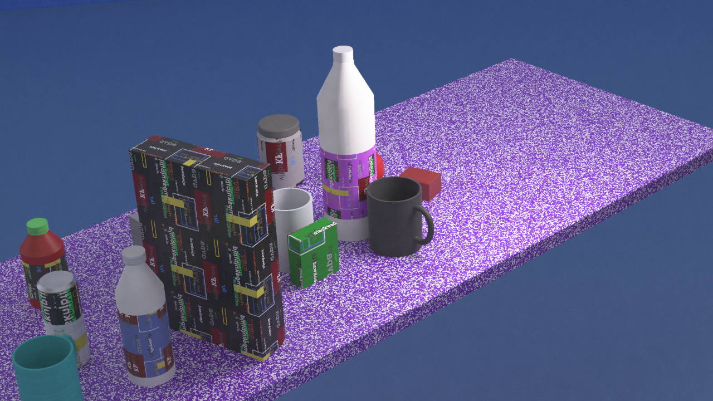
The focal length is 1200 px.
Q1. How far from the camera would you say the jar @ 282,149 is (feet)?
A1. 7

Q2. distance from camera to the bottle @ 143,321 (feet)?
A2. 5

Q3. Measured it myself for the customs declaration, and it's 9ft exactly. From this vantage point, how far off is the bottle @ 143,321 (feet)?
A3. 9

